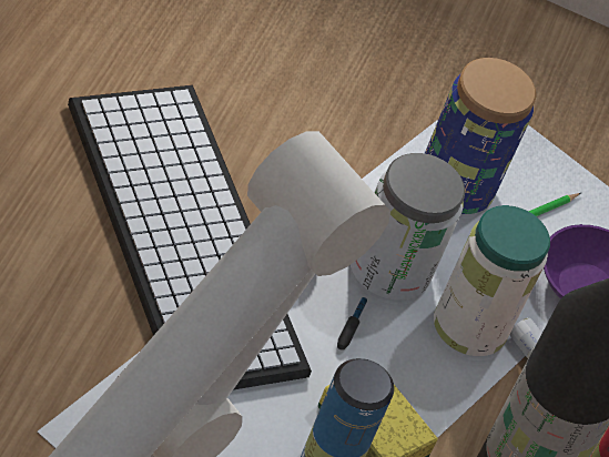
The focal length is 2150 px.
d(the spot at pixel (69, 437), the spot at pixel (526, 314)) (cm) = 65
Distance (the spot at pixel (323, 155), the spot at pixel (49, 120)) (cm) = 57
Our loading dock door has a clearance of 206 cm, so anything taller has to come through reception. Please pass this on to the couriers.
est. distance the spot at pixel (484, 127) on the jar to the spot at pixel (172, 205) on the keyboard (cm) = 31
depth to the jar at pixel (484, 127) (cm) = 205
